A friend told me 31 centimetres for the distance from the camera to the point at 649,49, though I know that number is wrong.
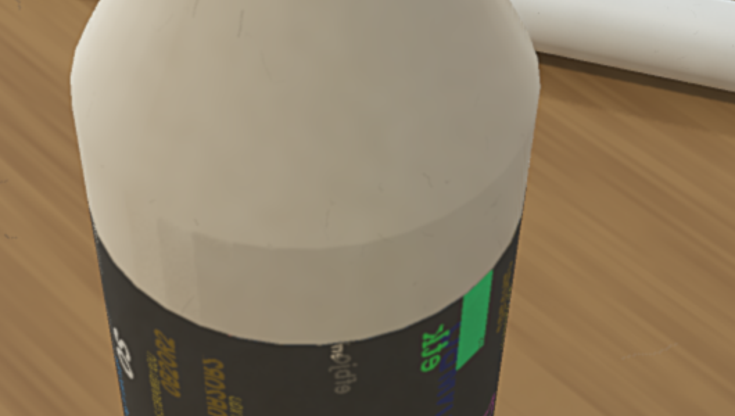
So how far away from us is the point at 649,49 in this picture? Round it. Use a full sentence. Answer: Measured from the camera, the point at 649,49 is 44 centimetres away.
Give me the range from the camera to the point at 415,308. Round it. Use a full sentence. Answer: The camera is separated from the point at 415,308 by 23 centimetres.
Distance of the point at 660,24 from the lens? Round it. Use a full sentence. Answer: Seen from the camera, the point at 660,24 lies at a depth of 44 centimetres.
